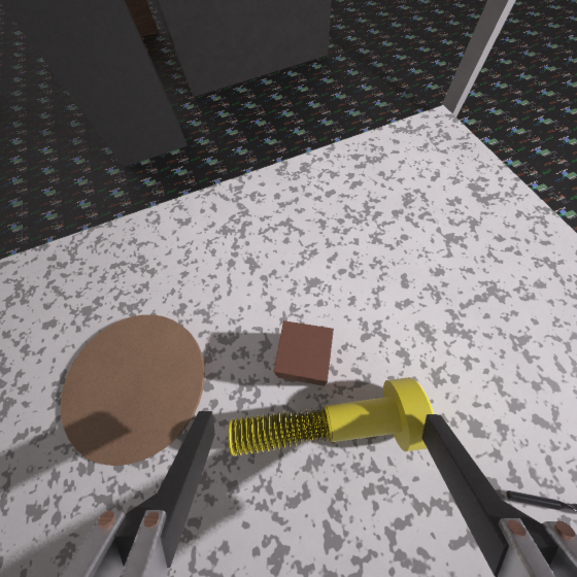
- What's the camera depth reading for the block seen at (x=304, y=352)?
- 0.167m
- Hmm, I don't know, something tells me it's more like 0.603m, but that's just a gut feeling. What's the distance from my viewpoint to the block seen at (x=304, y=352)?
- 0.167m
